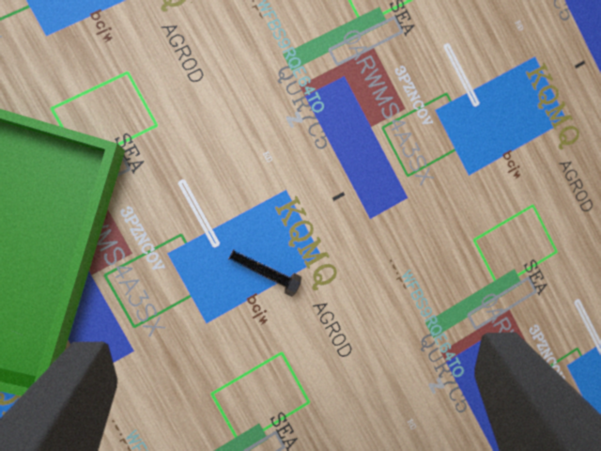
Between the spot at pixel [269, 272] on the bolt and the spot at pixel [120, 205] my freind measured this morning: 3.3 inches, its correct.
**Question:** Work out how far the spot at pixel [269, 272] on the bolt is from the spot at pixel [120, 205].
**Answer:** 3.3 inches

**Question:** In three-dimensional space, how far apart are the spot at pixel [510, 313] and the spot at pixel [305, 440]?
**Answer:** approximately 5.4 inches

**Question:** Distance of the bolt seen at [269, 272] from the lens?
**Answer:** approximately 10.1 inches

